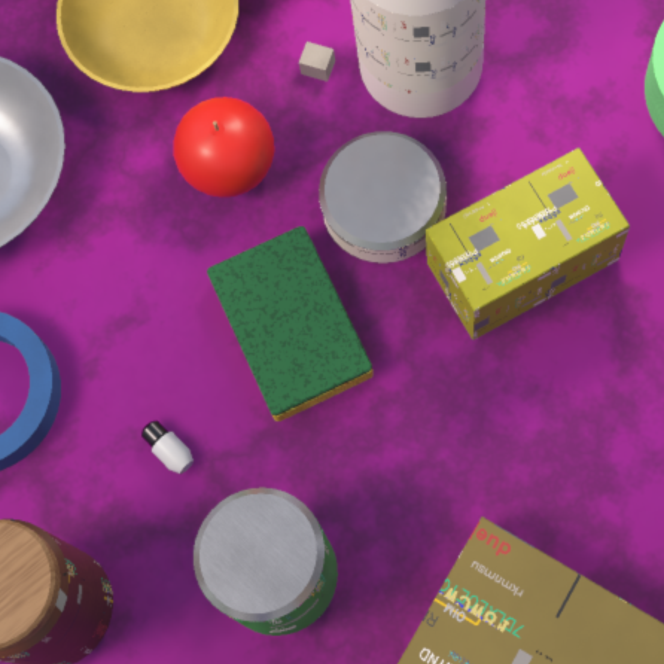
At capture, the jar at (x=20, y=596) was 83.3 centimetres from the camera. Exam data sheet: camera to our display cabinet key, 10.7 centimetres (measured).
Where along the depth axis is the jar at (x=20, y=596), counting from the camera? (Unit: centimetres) 83.3 centimetres
